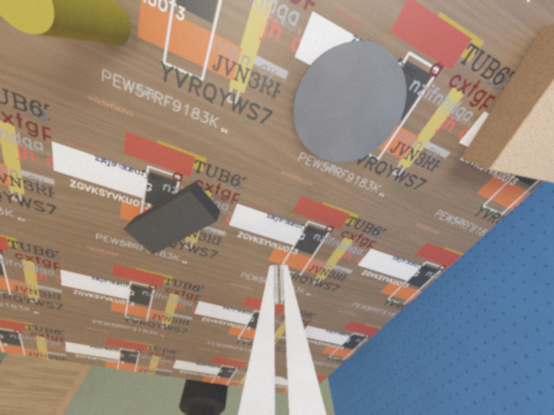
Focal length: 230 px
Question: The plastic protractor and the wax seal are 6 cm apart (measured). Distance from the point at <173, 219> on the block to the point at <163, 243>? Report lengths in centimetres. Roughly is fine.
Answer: 3

